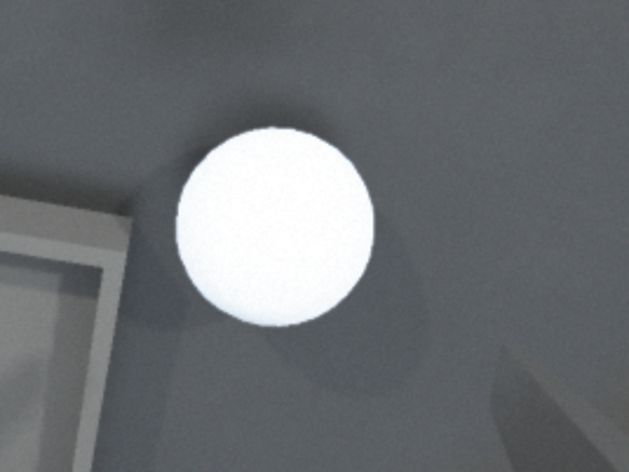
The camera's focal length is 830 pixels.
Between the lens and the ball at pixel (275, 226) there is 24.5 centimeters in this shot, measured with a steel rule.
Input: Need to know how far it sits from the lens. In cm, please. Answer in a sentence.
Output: The camera is separated from the ball at pixel (275, 226) by 24.5 centimeters.
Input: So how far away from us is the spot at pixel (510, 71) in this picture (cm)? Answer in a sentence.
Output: The spot at pixel (510, 71) sits 30 centimeters from the camera.
